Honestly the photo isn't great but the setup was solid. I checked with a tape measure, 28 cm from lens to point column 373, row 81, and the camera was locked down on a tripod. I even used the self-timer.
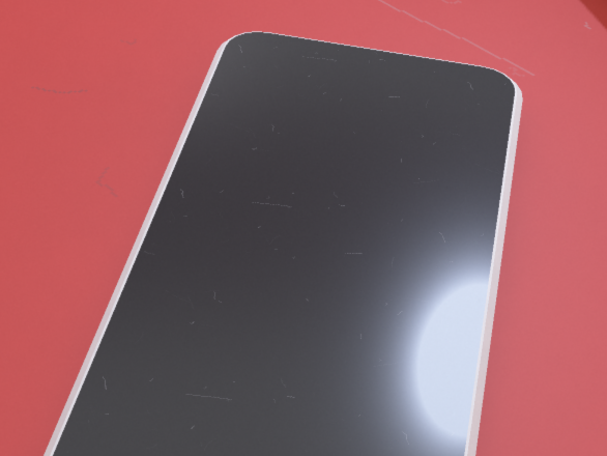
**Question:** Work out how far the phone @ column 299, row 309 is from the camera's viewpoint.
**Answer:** approx. 23.1 cm

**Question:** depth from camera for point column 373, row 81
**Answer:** 28 cm

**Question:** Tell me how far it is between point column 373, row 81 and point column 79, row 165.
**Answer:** approx. 5.9 cm

